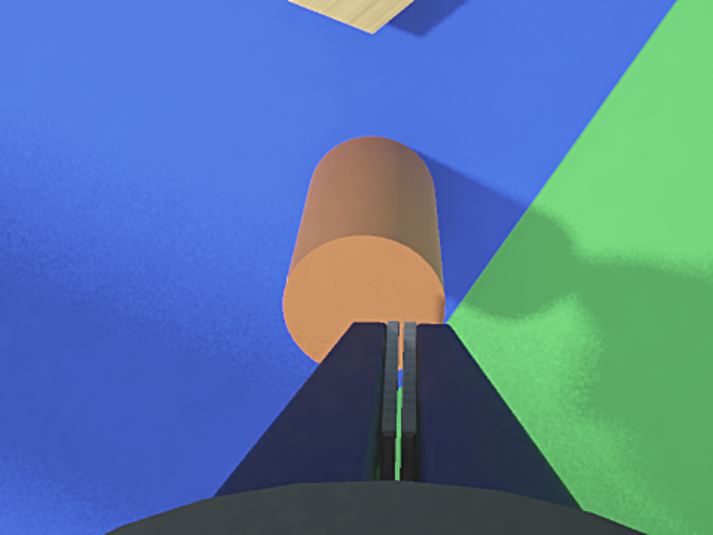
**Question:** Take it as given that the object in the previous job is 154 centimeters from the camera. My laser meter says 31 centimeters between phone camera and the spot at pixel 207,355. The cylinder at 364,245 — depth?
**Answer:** That's 20.7 centimeters.

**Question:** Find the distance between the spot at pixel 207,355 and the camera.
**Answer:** The camera is 31 centimeters from the spot at pixel 207,355.

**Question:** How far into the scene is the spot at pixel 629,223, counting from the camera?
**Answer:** It's 28 centimeters away.

